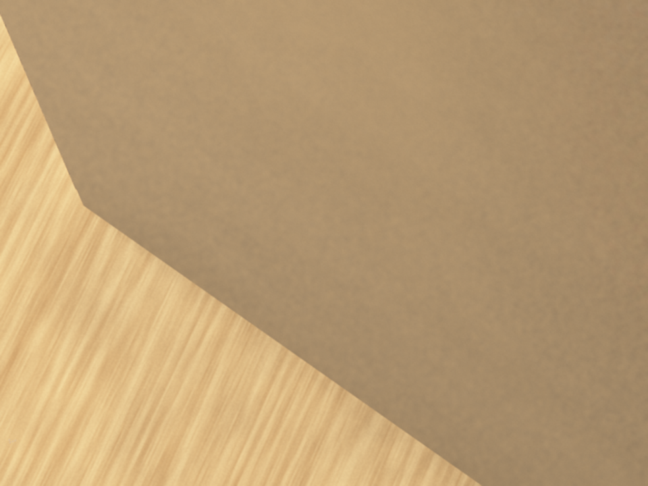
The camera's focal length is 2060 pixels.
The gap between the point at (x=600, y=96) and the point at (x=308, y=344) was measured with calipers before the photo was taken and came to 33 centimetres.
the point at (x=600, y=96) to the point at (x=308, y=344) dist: 33 centimetres.
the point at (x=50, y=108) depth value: 61.3 centimetres.
